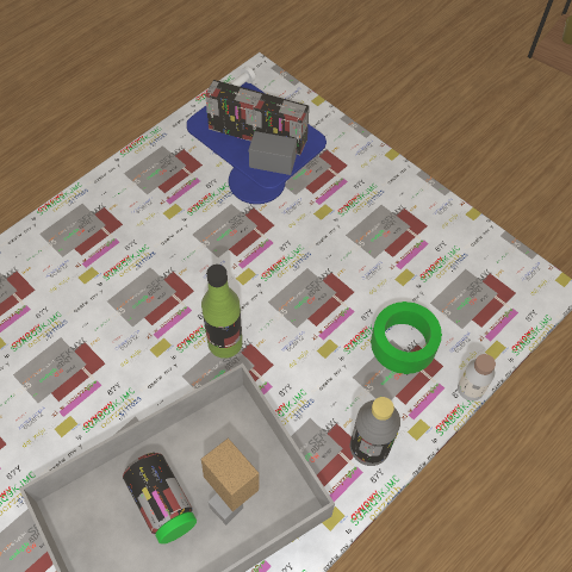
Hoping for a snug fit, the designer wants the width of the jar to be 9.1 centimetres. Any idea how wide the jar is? 6.7 centimetres
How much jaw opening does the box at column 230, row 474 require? 6.4 centimetres
